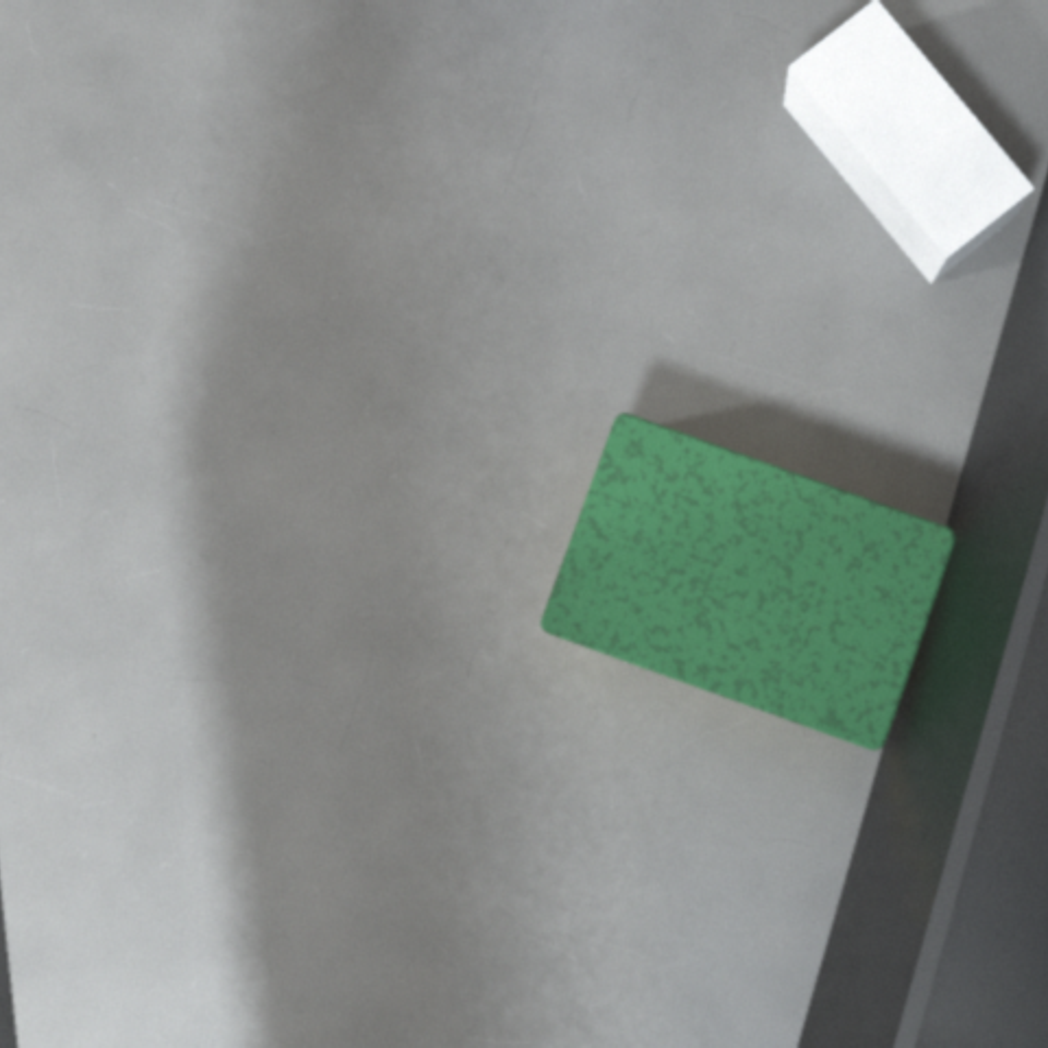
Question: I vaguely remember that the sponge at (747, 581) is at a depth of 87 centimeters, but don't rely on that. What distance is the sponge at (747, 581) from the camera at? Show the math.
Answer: Physical span ≈ 7.2 cm
Opposite edges: (709, 690), (788, 470)
Span in pixels = sqrt((788 - 709)^2 + (690 - 470)^2) = 234 px
Focal length ≈ 1590 px
Depth = focal length * physical span / span in pixels = 1590 * 7.2 / 234 = 48.9 cm
